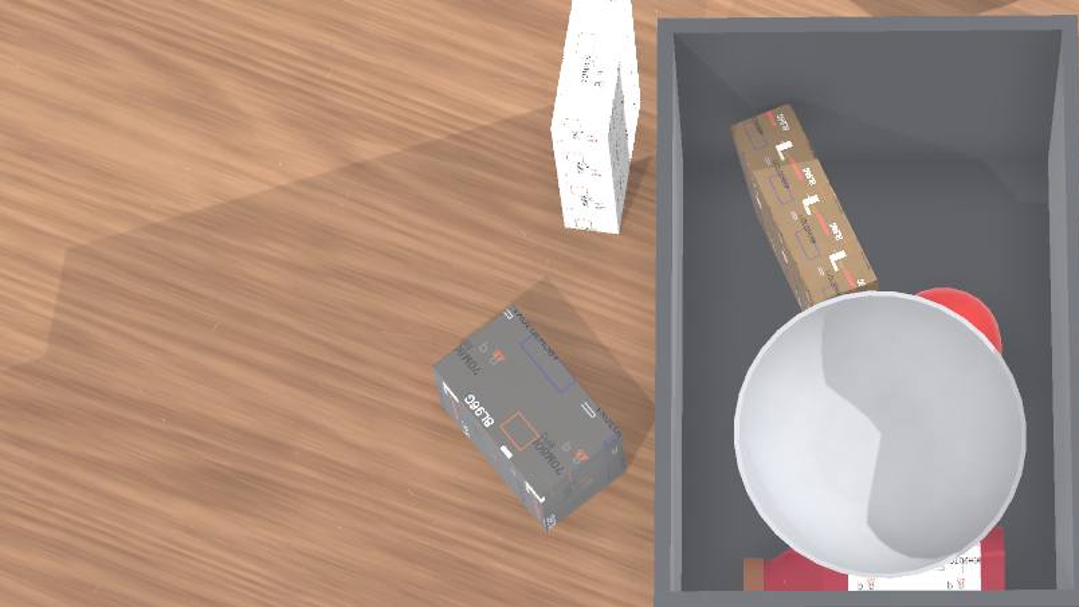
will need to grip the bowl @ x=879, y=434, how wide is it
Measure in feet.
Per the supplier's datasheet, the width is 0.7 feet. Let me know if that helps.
0.7 feet
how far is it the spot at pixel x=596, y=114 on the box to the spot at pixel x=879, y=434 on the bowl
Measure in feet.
about 1.1 feet
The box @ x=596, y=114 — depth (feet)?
about 12.4 feet
